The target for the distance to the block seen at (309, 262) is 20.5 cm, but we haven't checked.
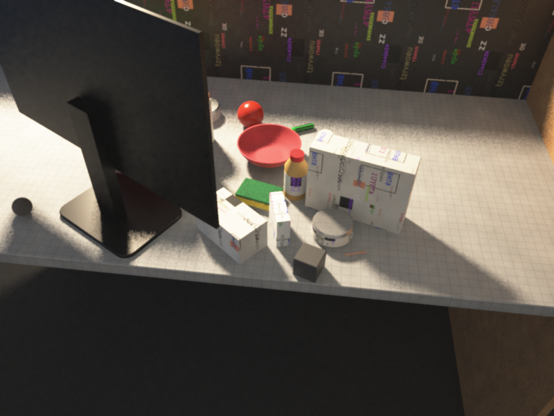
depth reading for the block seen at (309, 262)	95.2 cm.
